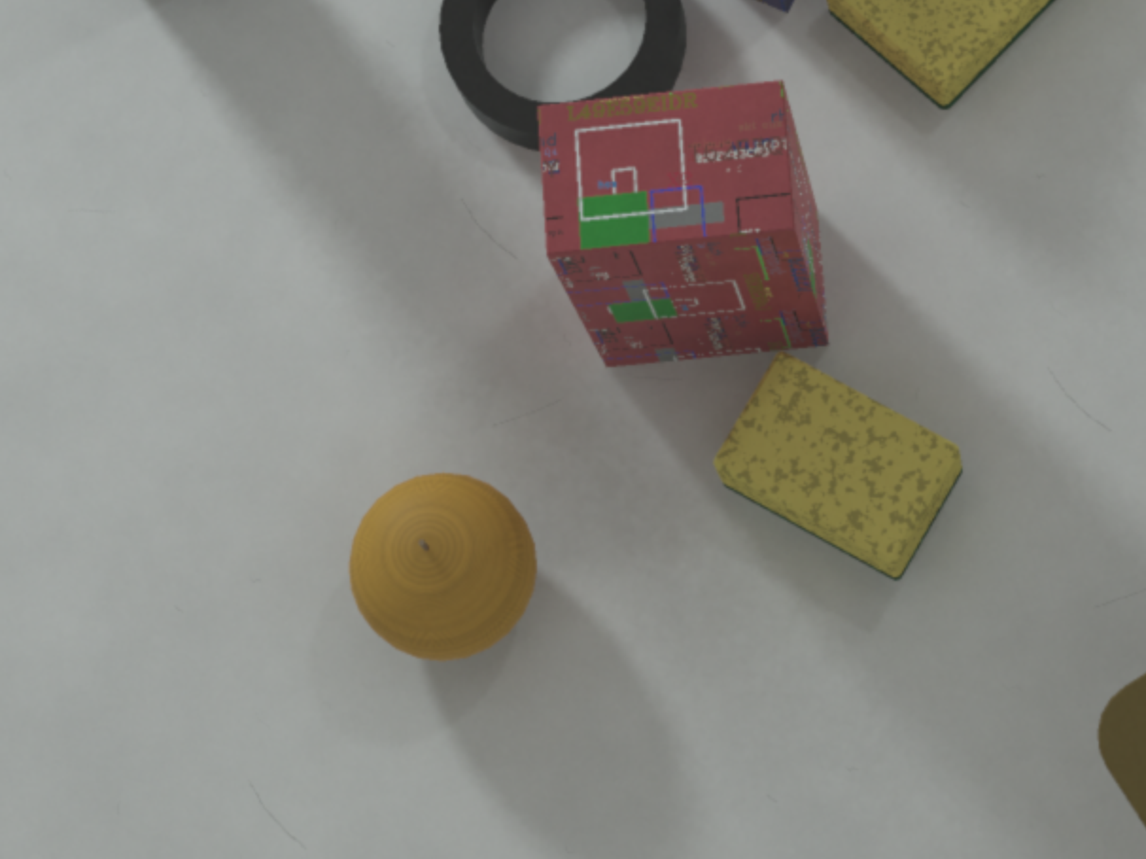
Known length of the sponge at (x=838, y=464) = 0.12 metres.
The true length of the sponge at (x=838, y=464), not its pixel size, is 0.12 metres.
